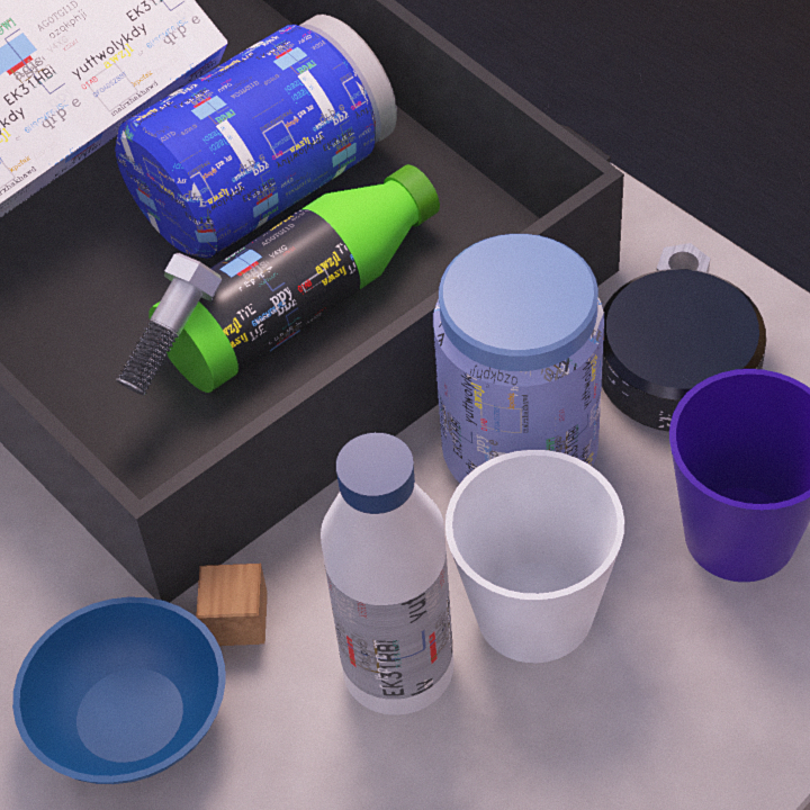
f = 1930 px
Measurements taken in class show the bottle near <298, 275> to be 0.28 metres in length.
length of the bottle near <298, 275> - 0.28 metres
